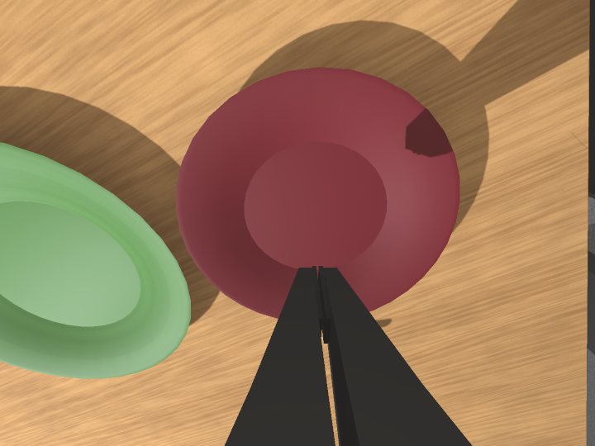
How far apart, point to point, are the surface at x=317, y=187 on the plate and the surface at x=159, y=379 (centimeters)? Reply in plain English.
The 3D distance between the surface at x=317, y=187 on the plate and the surface at x=159, y=379 comes to 24cm.

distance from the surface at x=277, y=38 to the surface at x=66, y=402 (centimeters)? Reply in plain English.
Measured point to point, the surface at x=277, y=38 and the surface at x=66, y=402 are 38cm apart.

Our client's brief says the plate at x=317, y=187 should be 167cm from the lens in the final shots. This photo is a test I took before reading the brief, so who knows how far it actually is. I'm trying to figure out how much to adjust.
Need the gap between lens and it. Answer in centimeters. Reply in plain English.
The camera is separated from the plate at x=317, y=187 by 16cm.

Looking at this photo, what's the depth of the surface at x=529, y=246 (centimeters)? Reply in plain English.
The depth of the surface at x=529, y=246 is 18cm.

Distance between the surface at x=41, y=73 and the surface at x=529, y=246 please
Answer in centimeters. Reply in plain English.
The distance from the surface at x=41, y=73 to the surface at x=529, y=246 is 30cm.

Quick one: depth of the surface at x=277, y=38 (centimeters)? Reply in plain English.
The camera sees the surface at x=277, y=38 at a depth of 12cm.

